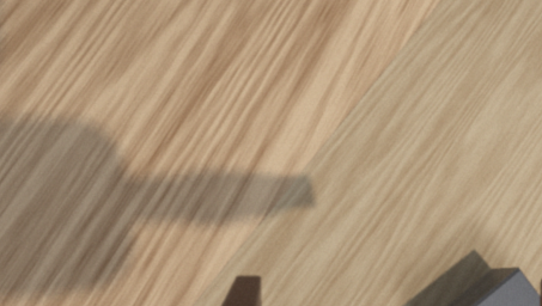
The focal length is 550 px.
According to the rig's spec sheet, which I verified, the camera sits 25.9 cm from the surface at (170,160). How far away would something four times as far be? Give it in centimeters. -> It works out to 103.6 cm.
